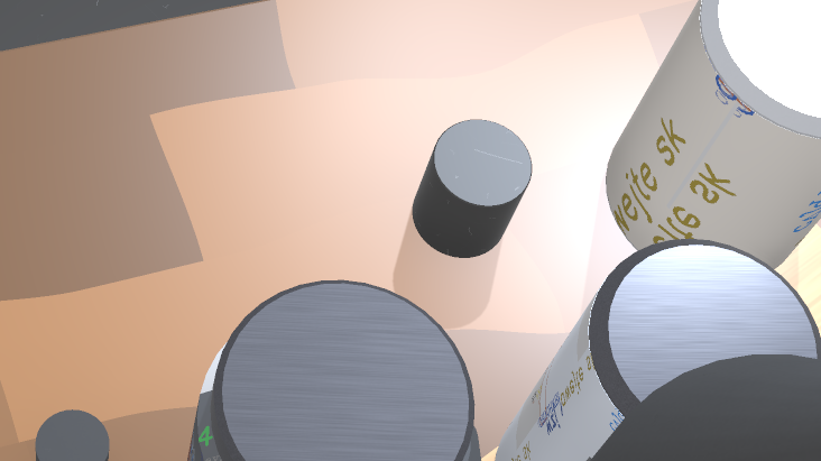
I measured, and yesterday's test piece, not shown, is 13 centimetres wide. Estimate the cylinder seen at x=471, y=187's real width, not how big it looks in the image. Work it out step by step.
Distance: about 57.2 cm
Edges: (427, 167), (514, 210)
Size in the image = sqrt((514 - 427)^2 + (210 - 167)^2) = 97 px
Focal length: about 1700 px
Actual size = distance * size in the image / focal length = 57.2 * 97 / 1700 = 3.3 cm
